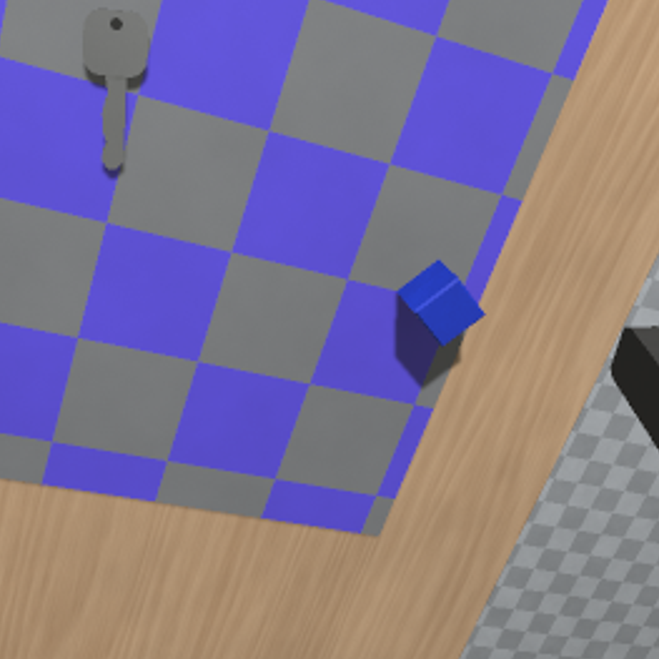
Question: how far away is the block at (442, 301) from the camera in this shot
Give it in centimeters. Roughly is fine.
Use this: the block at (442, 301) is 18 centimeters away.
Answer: No need to estimate: it's 18 centimeters.

